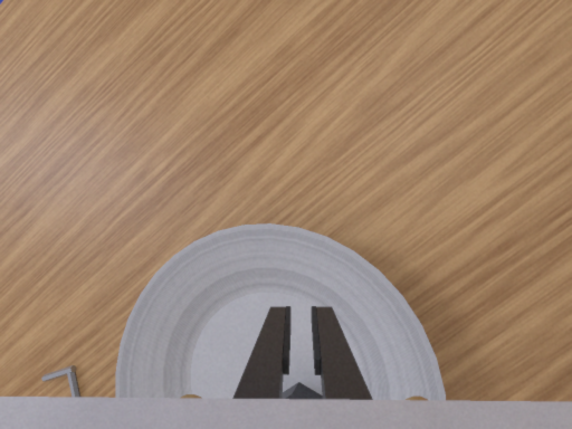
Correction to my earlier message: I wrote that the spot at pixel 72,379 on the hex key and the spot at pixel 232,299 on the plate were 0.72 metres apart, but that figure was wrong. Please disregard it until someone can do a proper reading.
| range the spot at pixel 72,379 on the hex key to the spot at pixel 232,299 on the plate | 0.13 metres |
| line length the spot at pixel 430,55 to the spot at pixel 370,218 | 0.1 metres |
